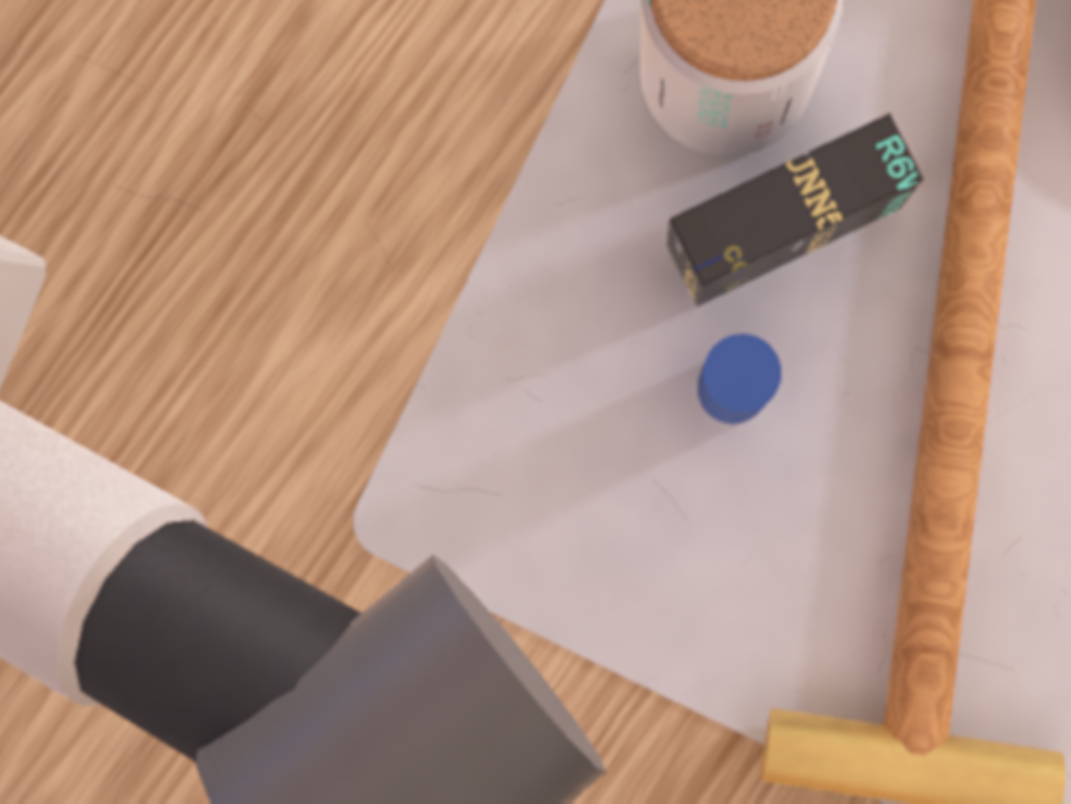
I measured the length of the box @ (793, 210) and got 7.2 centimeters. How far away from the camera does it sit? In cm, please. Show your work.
True size = 7.2 cm, as given
Edge pixels: (678, 265), (909, 153)
Apparent size = √((909 − 678)² + (265 − 153)²) = 257 px
Focal length ≈ 2180 px
Depth = focal length × true size ÷ apparent size = 2180 × 7.2 ÷ 257 = 61.1 cm
